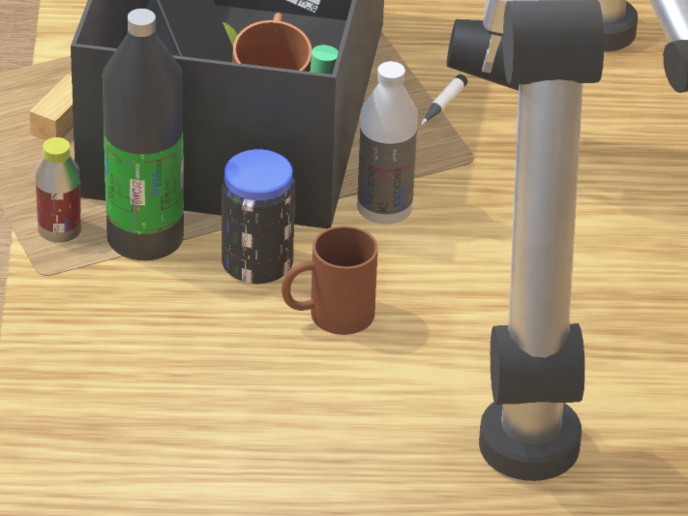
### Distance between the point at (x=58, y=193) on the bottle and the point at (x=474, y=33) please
That's roughly 0.51 m.

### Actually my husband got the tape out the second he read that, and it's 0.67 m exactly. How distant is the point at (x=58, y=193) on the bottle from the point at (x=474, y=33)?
Straight line: 0.67 m.

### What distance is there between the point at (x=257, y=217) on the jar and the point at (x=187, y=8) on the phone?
Straight line: 0.4 m.

